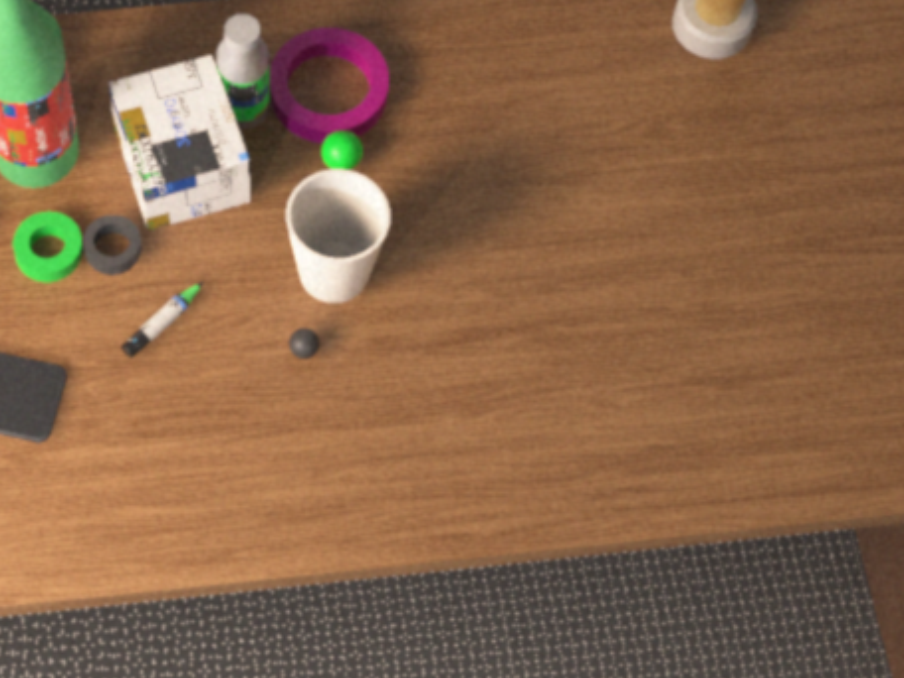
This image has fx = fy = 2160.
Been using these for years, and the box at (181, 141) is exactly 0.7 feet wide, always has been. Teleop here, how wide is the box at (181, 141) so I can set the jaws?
0.7 feet.

